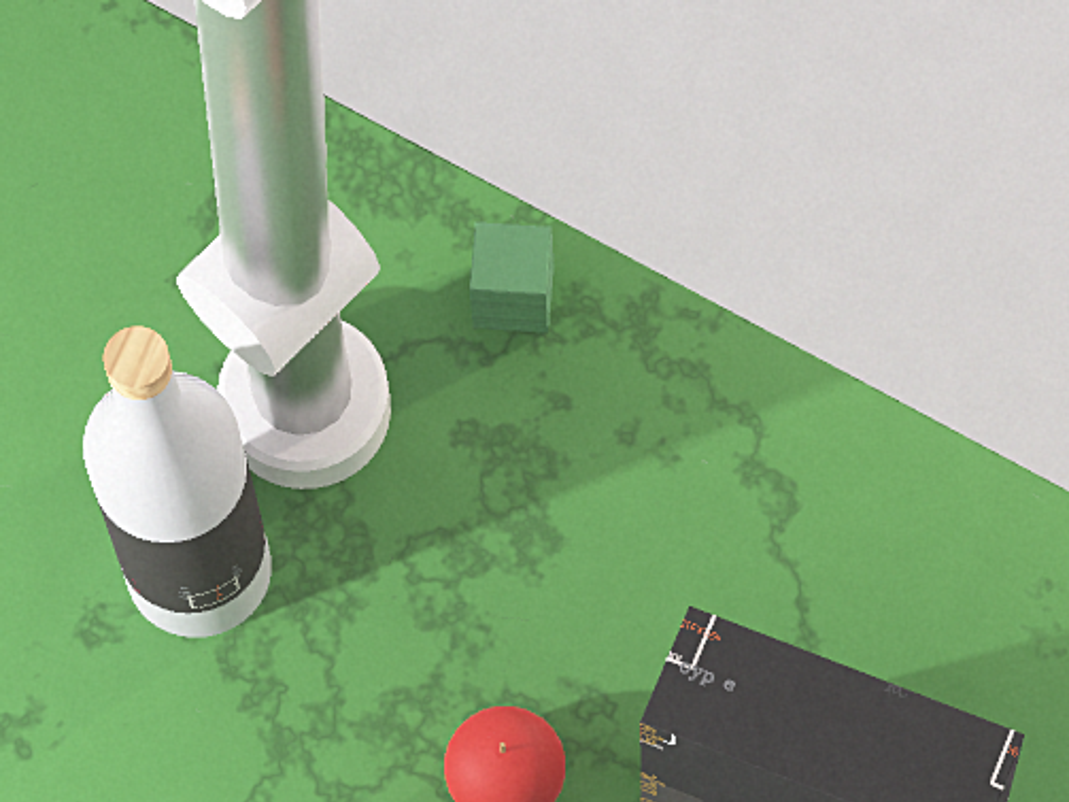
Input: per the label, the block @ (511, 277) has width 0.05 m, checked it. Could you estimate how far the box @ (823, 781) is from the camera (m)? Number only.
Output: 2.54
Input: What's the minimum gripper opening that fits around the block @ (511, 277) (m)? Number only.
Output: 0.05
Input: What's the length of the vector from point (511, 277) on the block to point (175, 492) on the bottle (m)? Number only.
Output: 0.32
